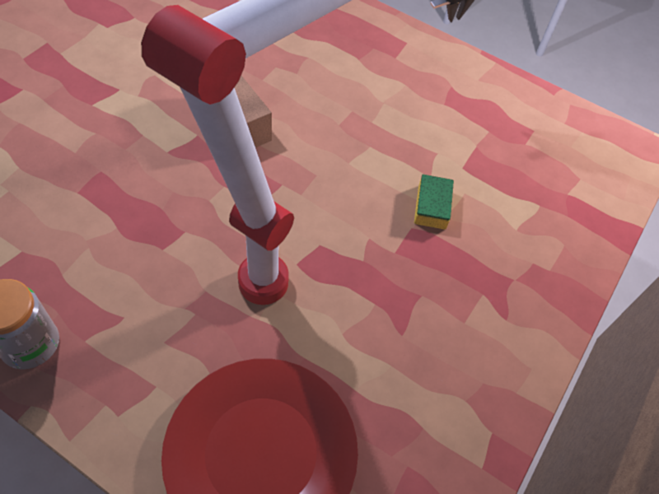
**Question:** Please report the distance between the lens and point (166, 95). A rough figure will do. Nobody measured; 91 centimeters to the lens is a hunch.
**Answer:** Somewhere near 123 centimeters.

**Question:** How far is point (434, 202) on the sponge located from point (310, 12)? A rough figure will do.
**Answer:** approx 54 centimeters

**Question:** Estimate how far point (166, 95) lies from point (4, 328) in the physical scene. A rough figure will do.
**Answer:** About 58 centimeters apart.

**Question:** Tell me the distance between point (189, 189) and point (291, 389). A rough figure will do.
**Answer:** ~40 centimeters

